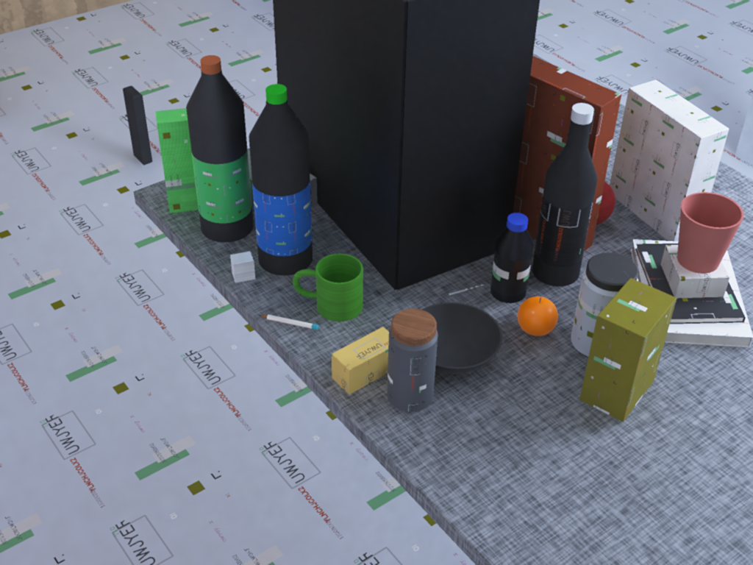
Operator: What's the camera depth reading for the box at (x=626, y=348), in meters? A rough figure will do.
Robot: 1.3
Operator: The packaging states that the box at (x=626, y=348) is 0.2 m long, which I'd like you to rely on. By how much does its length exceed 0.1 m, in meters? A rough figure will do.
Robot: 0.1
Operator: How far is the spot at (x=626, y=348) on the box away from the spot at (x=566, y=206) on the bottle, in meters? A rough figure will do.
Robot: 0.3
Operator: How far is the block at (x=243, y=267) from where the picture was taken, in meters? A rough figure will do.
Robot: 1.7
